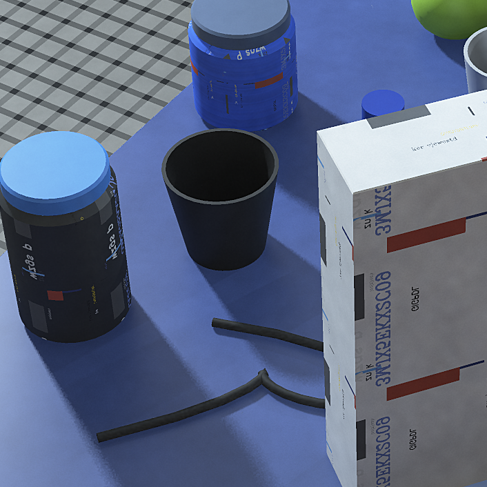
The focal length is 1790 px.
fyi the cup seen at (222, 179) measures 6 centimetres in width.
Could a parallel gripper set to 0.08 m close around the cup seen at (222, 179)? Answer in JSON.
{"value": true}
